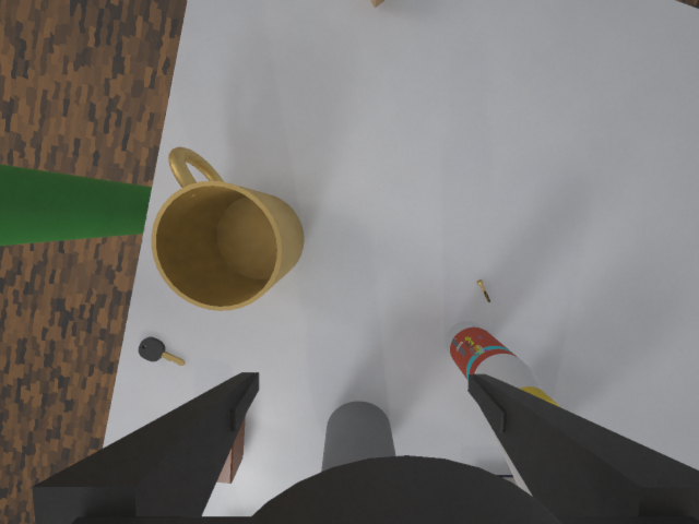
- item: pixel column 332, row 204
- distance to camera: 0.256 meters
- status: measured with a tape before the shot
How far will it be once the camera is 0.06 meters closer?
0.196 meters
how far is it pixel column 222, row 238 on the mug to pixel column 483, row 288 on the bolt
0.25 meters
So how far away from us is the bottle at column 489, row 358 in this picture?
0.207 meters
